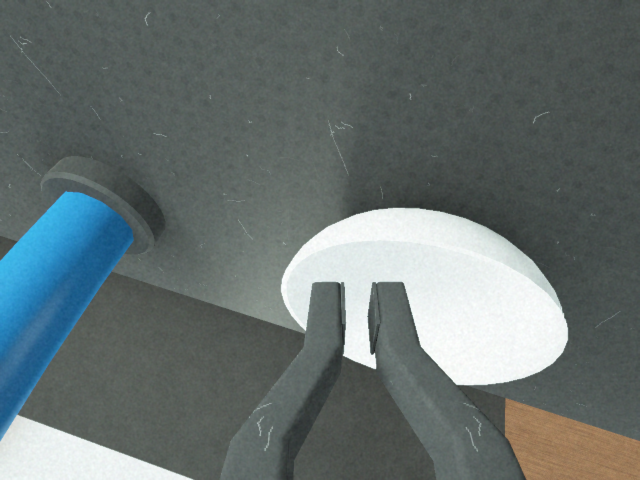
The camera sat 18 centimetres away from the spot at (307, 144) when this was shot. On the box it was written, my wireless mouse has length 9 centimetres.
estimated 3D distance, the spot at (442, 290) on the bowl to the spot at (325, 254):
7 centimetres
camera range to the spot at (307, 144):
18 centimetres
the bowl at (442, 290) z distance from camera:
23 centimetres
